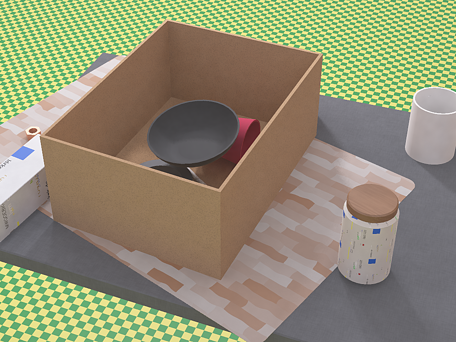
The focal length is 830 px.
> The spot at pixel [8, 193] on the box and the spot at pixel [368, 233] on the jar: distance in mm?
Approx. 552 mm.
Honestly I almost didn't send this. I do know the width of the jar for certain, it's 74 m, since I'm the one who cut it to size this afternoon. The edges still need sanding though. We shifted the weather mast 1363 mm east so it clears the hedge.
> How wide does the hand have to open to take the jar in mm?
About 74 mm, going by the photo. Is 74 m a typo?
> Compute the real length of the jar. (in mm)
Approx. 147 mm.
